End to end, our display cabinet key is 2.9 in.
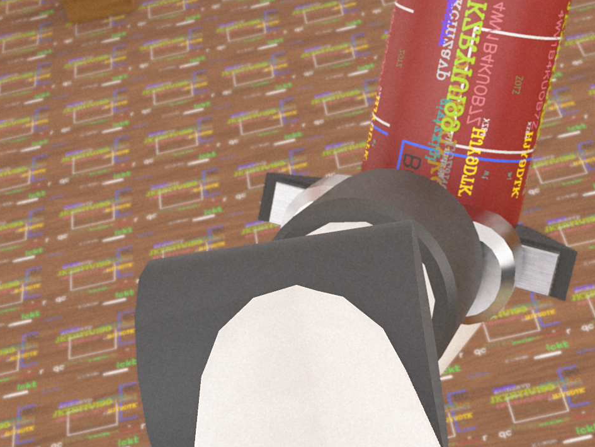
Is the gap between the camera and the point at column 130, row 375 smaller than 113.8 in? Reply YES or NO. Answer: YES
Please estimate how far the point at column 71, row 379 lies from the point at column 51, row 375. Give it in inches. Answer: 1.7 in
